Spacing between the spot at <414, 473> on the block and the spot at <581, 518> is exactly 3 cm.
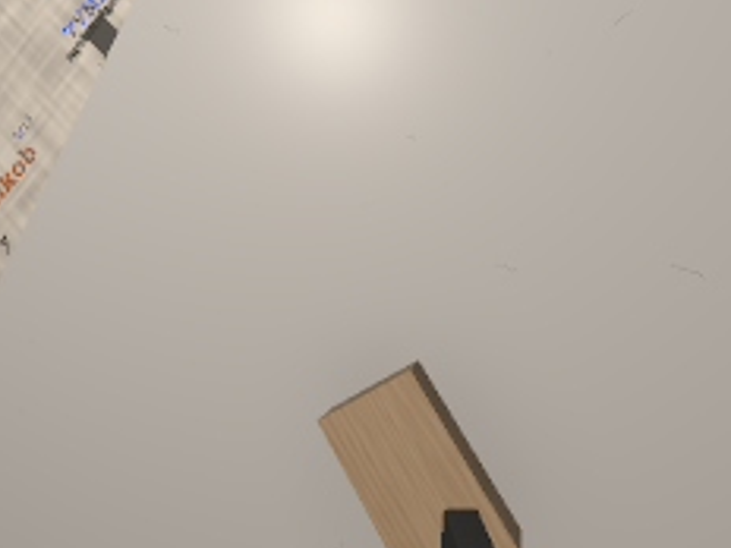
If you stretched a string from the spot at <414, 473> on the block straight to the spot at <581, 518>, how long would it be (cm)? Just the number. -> 3
